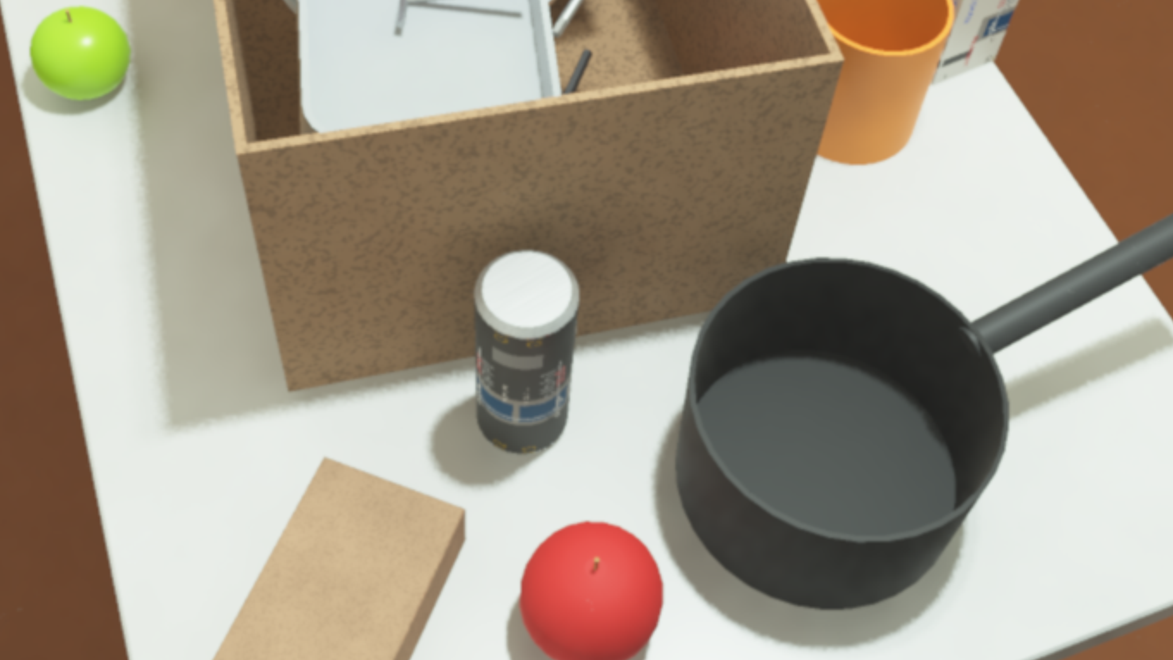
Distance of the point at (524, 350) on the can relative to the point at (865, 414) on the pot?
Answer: 0.234 metres.
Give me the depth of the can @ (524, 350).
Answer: 0.746 metres.
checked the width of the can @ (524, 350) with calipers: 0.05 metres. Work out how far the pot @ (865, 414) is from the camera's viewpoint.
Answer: 0.873 metres.
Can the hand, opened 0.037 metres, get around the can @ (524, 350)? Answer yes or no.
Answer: No.
